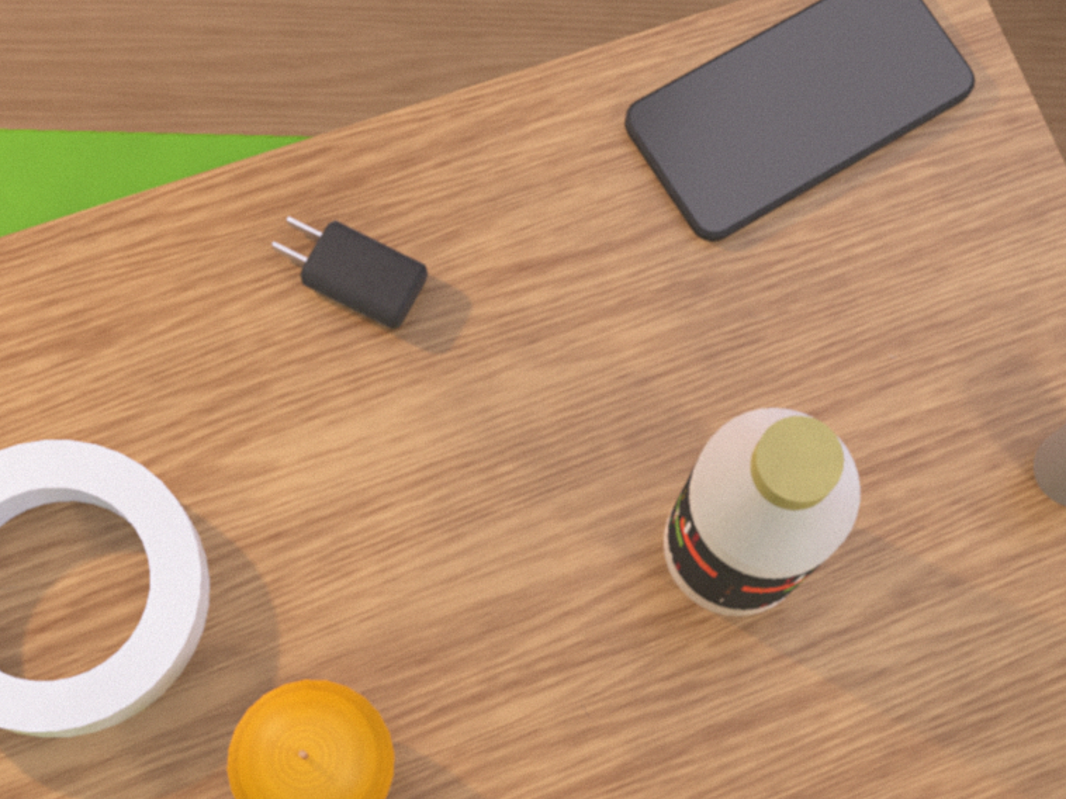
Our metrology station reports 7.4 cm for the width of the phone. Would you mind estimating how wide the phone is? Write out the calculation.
True size = 7.4 cm (as stated)
Answer: 7.4 cm
